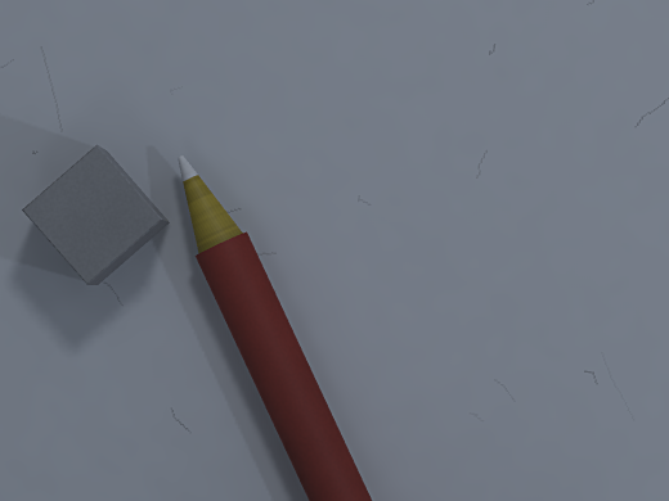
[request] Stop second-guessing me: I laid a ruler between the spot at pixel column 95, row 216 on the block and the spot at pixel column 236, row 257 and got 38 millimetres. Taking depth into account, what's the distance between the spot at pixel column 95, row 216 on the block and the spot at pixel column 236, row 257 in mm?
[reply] 38 millimetres
